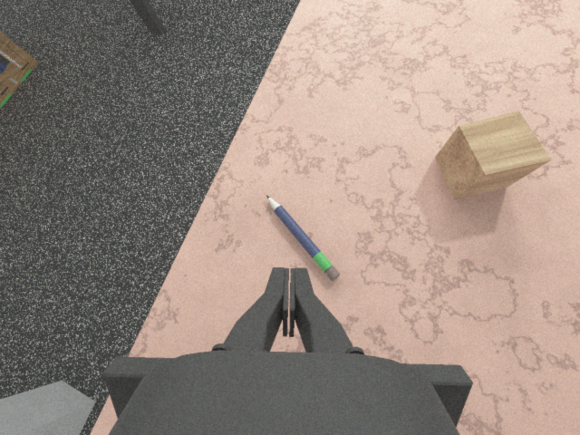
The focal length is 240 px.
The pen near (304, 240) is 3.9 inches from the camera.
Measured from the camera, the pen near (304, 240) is 3.9 inches away.
